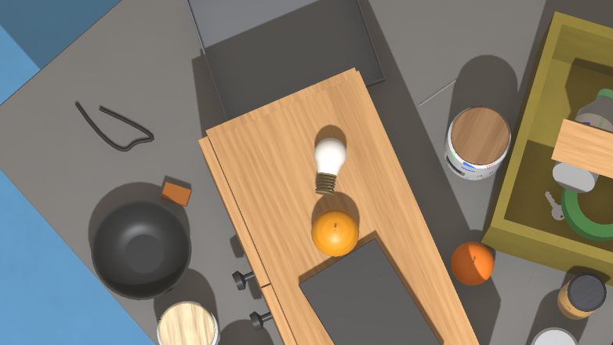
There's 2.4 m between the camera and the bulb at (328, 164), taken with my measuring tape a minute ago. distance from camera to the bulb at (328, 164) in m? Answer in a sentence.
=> The camera is 2.4 m from the bulb at (328, 164).
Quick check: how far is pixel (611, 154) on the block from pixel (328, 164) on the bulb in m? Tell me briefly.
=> Straight line: 0.31 m.
